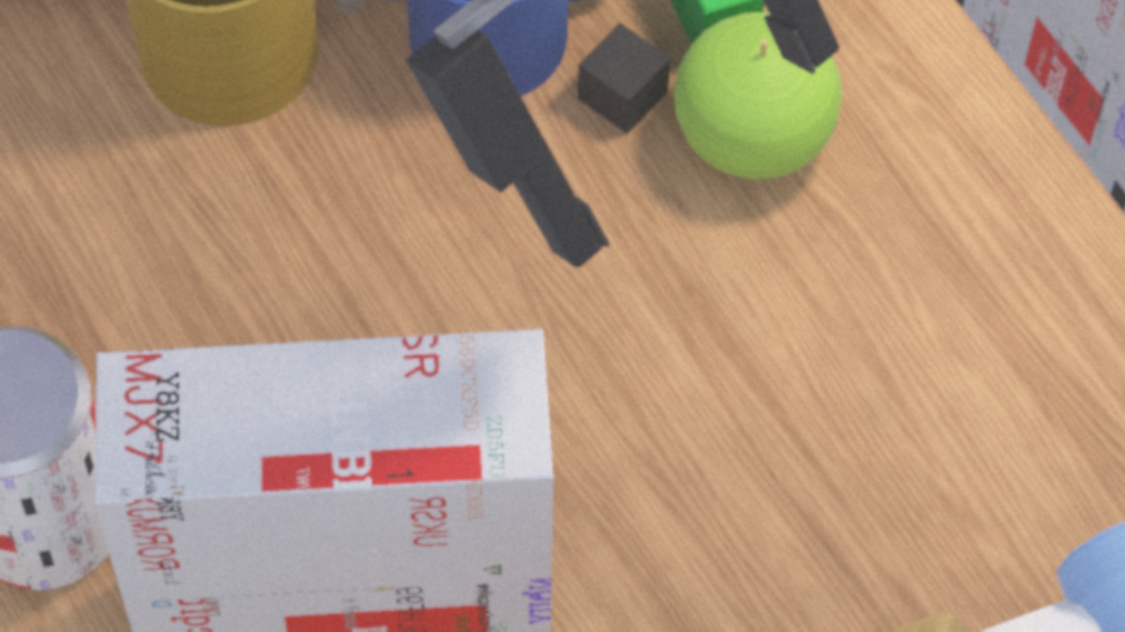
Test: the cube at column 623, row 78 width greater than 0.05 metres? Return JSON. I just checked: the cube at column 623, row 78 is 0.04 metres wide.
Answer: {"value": false}
